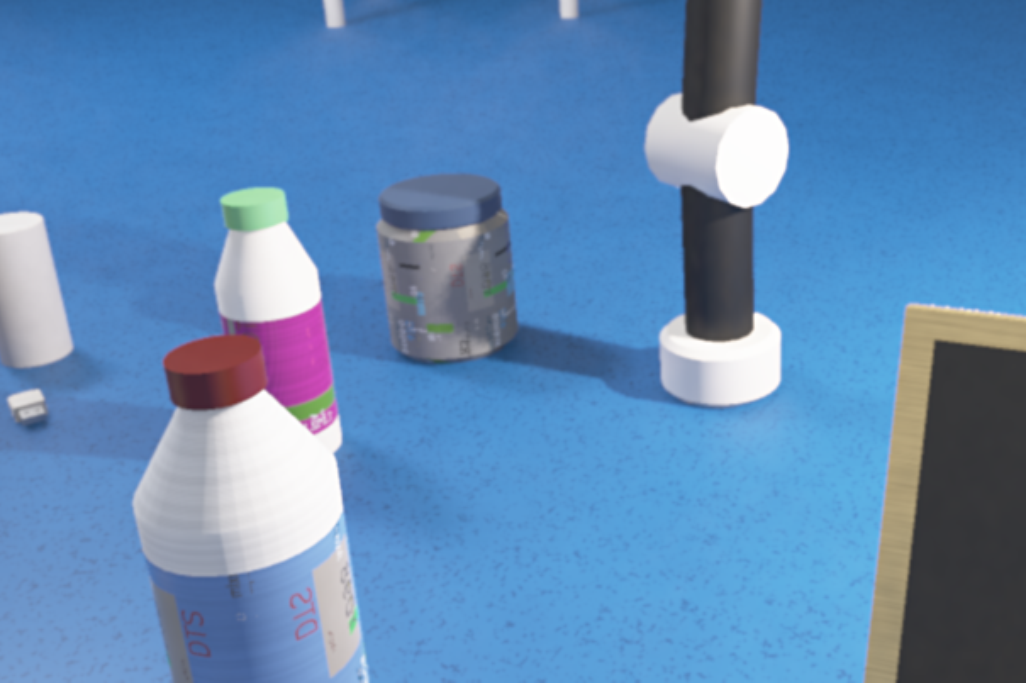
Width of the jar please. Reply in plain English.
Approximately 7.6 cm.

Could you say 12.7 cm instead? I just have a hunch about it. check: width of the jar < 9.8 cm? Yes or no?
Yes

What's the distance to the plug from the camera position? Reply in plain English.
It's about 68.6 cm away.

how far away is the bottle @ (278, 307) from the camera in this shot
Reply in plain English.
Approximately 59.9 cm.

